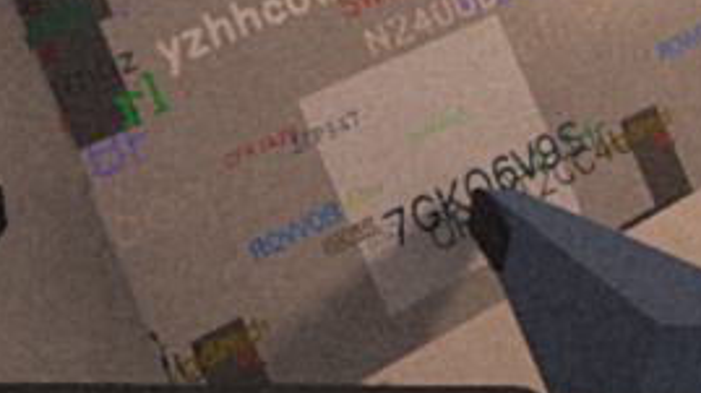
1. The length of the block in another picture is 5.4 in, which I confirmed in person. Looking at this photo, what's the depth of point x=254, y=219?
Around 4.8 in
